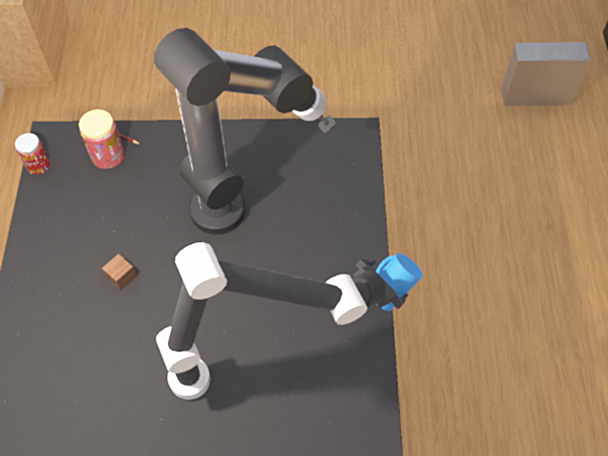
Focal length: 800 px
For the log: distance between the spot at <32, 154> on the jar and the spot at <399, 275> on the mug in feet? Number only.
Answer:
3.2
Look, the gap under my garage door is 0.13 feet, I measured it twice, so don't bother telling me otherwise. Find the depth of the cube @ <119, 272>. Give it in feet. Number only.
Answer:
6.1
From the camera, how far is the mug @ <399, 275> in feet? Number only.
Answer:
5.8
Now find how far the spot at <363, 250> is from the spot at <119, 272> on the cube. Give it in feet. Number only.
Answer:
1.9
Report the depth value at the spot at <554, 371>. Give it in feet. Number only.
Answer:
9
